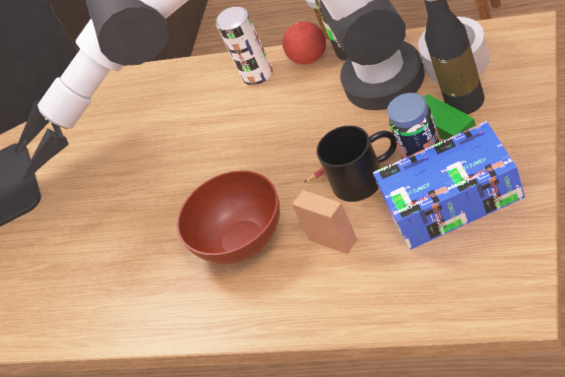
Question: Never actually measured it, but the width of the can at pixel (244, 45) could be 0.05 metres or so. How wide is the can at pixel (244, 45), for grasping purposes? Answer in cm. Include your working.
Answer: Depth ≈ 184.4 cm
Endpoints: (230, 52), (259, 39)
Apparent size = √((259 - 230)² + (52 - 39)²) = 32 px
Focal length ≈ 1160 px
Real size = depth · apparent size / focal length = 184.4 · 32 / 1160 = 5.1 cm
